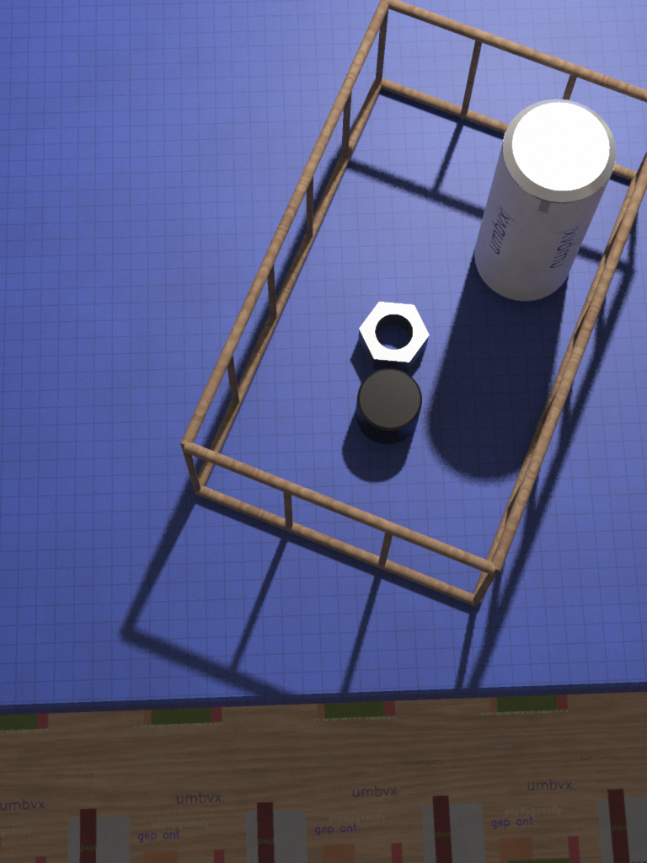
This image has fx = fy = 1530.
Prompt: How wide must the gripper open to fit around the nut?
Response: ~3.6 cm

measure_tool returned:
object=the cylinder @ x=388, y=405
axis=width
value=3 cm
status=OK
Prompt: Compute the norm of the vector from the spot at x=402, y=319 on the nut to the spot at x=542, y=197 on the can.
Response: ~12.2 cm

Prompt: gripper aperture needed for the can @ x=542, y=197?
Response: ~4.8 cm

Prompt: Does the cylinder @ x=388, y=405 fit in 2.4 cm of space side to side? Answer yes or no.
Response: no

